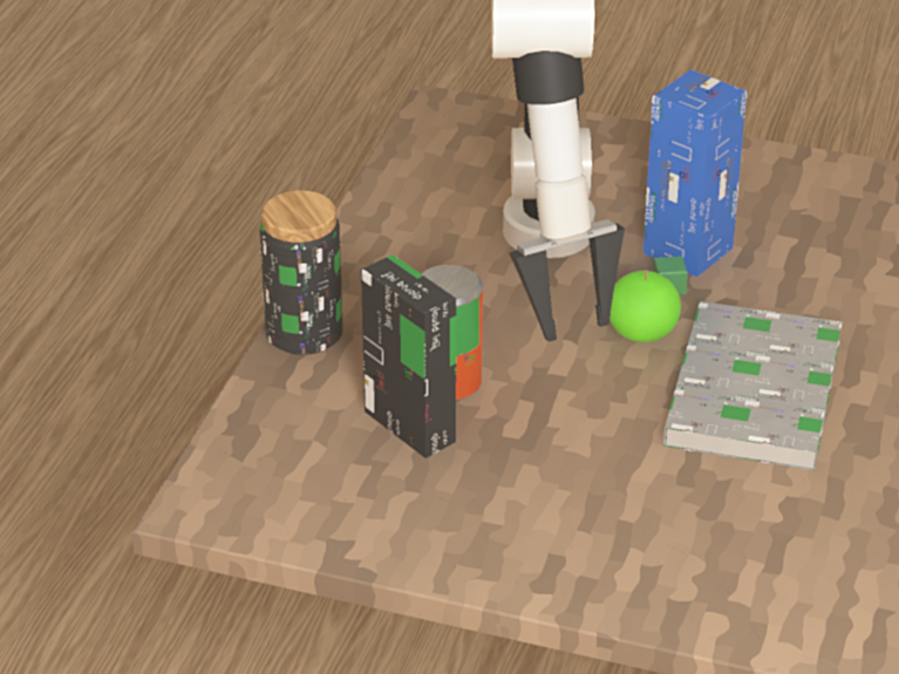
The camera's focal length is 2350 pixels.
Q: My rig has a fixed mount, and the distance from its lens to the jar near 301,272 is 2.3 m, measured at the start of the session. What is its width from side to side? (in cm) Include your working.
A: Depth ≈ 230.0 cm (your figure)
Edge pixels: (262, 274), (340, 271)
Apparent span = √((340 − 262)² + (274 − 271)²) = 78 px
Actual span = depth × apparent span / focal length = 230.0 × 78 / 2350 = 7.6 cm
